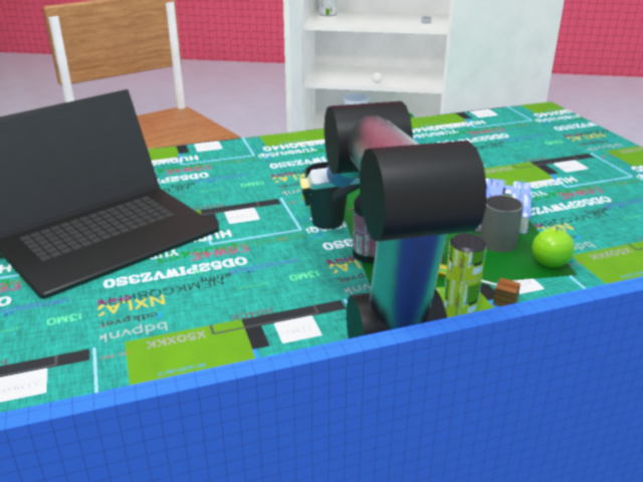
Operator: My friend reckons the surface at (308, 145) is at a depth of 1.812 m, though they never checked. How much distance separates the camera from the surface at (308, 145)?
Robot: Approx. 1.652 m.
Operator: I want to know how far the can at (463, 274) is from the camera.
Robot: Approx. 0.968 m.
